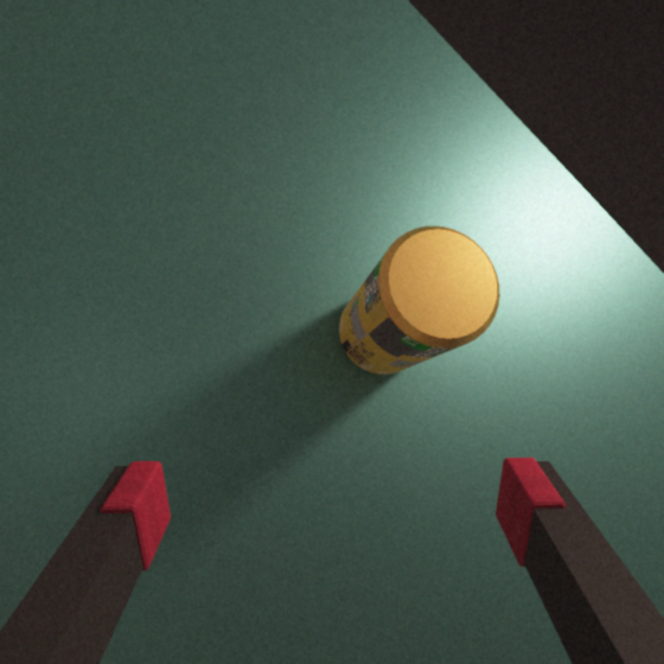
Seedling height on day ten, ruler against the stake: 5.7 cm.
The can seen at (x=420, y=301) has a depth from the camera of 22.7 cm.
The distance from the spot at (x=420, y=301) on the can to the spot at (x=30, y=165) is 30.4 cm.
